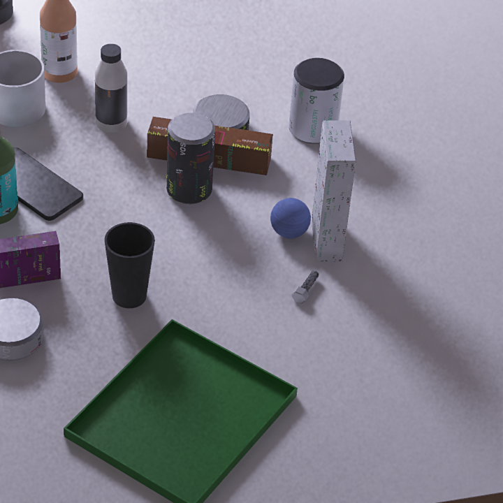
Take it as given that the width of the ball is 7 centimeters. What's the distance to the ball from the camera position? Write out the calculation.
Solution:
Real size = 7.0 cm (as stated)
Endpoints: (270, 217), (310, 217)
Size in pixels = 310 − 270 = 40 px
Focal length ≈ 1660 px
Depth = focal length × real size ÷ size in pixels = 1660 × 7.0 ÷ 40 = 290.5 cm
